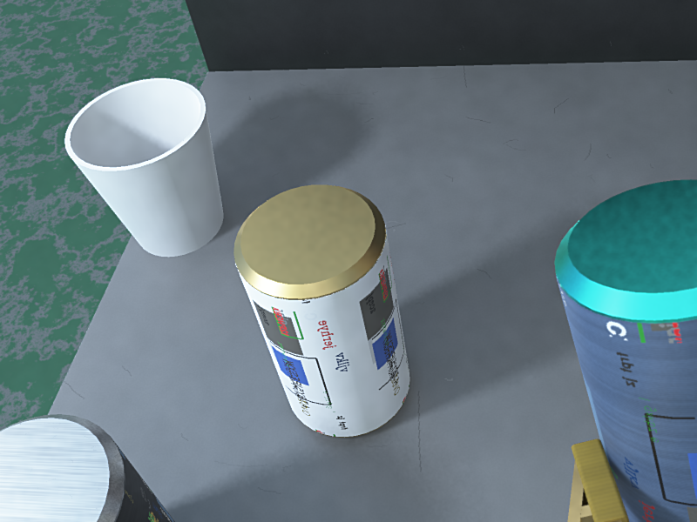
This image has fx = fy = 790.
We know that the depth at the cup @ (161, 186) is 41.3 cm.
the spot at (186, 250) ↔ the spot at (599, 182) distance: 24.2 cm
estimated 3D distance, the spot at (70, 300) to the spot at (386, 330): 114.7 cm
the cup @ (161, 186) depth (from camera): 41.3 cm
